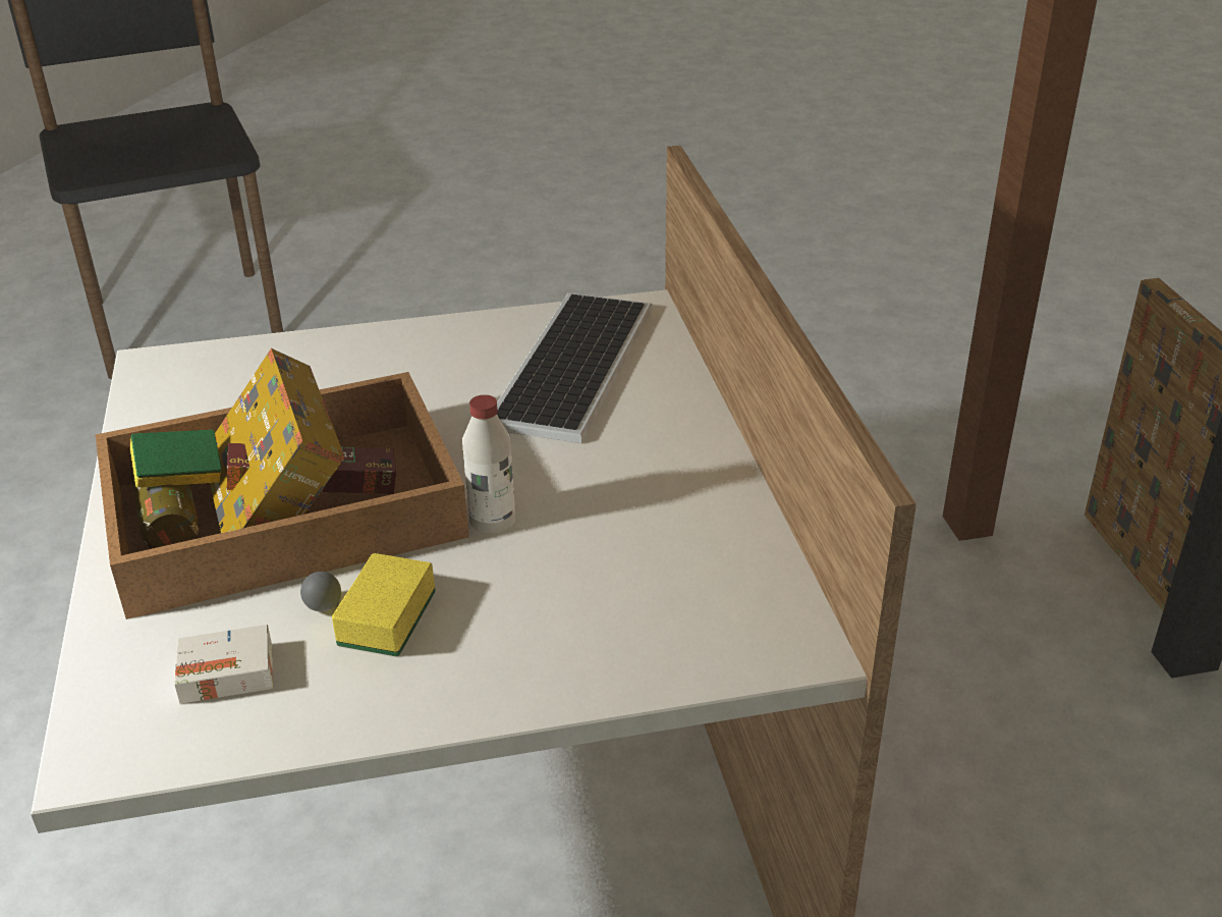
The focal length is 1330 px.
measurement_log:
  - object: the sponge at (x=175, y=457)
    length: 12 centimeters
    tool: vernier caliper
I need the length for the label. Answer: No need to estimate: it's 12 centimeters.
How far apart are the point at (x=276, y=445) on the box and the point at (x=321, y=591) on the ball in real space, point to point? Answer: It comes to 22 centimeters.
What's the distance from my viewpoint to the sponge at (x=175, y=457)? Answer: The depth is 194 centimeters.
